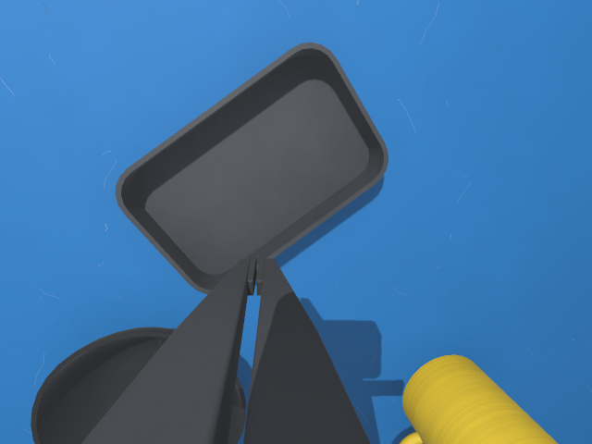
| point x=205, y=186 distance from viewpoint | 0.245 meters |
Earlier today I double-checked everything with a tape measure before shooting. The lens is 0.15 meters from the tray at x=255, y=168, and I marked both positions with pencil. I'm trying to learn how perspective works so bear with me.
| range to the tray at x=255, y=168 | 0.15 meters |
